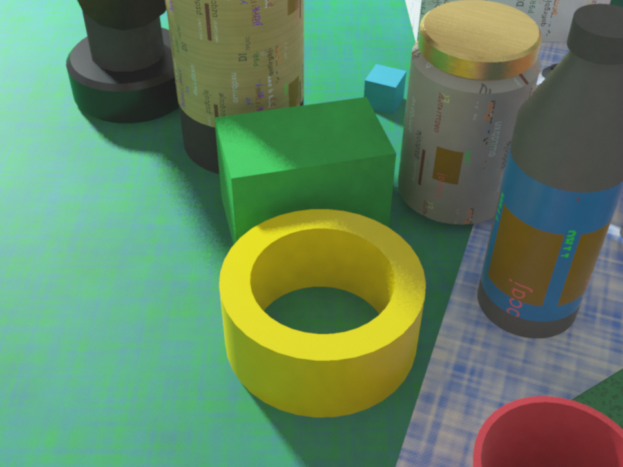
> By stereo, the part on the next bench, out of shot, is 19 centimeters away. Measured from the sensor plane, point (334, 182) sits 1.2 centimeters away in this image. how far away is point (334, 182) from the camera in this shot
I think there's been a mix-up: it looks like 46.9 centimeters, not 1.2 centimeters.
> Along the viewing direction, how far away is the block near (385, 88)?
59.4 centimeters
